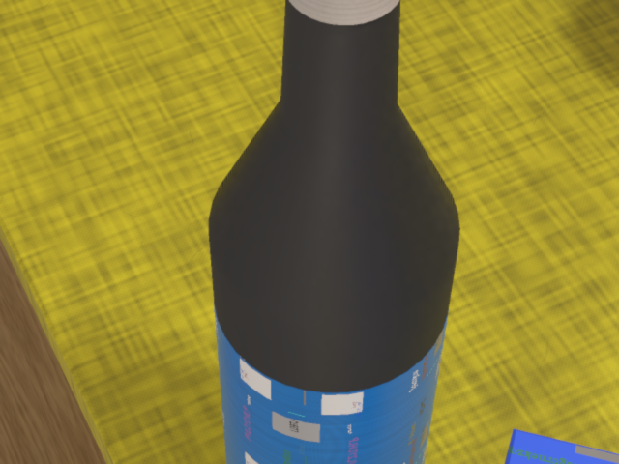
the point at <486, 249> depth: 0.65 m
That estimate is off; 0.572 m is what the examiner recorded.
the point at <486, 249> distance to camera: 0.572 m
